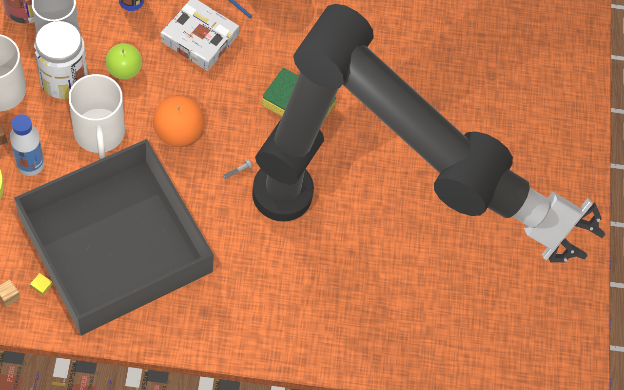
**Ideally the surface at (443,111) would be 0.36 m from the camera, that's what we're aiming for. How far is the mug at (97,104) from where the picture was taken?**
Approximately 2.17 m

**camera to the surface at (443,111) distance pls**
Approximately 2.24 m

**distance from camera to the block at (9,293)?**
Approximately 2 m

